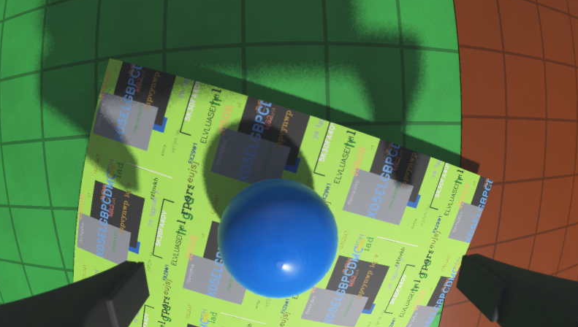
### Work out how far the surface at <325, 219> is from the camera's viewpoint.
About 100 millimeters.

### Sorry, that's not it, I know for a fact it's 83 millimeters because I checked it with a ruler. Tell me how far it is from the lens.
83 millimeters.

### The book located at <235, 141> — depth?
About 106 millimeters.

